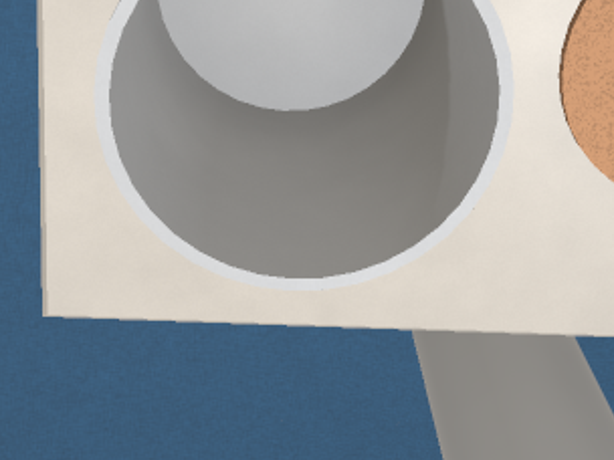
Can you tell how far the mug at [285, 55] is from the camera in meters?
About 0.317 meters
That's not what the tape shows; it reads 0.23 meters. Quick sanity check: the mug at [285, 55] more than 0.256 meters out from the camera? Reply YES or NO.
NO
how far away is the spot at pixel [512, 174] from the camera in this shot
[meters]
About 0.248 meters
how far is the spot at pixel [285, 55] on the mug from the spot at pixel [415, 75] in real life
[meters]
About 0.032 meters
